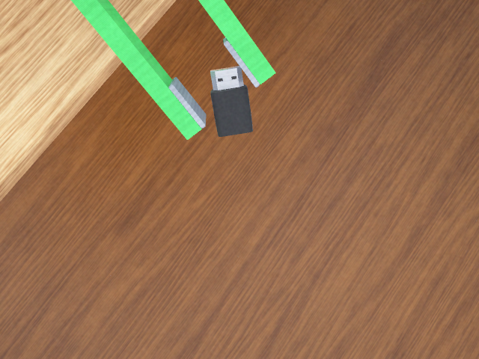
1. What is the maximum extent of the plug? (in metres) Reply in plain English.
The span of the plug along its longest direction is 0.03 metres.
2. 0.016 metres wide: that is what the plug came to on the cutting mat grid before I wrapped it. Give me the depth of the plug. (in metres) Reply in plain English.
In camera coordinates, the plug has a depth of 0.209 metres.
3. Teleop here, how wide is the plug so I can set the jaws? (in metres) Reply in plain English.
Width-wise, the plug comes in at 0.016 metres.
